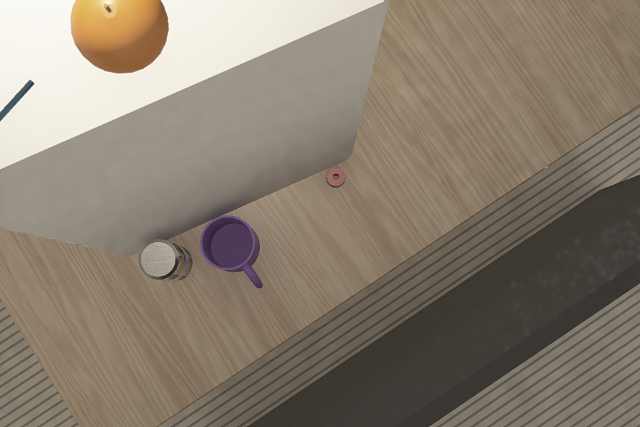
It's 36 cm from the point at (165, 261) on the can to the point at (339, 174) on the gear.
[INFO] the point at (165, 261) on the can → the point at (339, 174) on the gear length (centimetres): 36
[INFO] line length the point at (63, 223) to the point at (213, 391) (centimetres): 156
